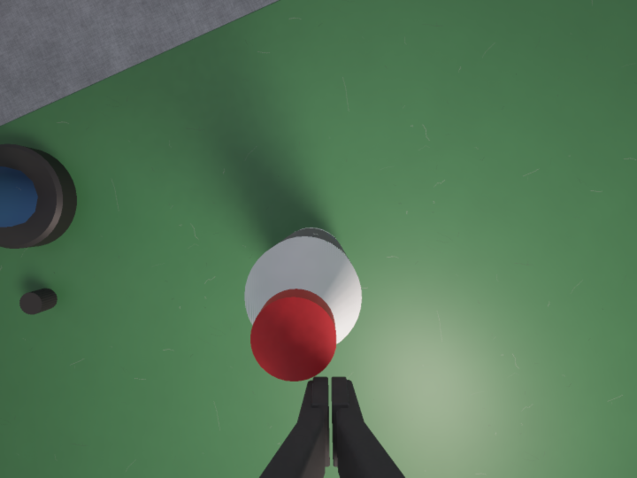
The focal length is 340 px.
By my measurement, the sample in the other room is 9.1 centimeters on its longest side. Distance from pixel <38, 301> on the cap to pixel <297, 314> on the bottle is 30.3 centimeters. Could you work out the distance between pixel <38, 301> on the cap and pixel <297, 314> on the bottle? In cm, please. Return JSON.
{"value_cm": 30.3}

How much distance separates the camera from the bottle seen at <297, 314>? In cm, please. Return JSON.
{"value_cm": 11.8}

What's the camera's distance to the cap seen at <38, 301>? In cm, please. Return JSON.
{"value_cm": 30.1}

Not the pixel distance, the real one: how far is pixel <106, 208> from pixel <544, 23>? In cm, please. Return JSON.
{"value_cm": 42}

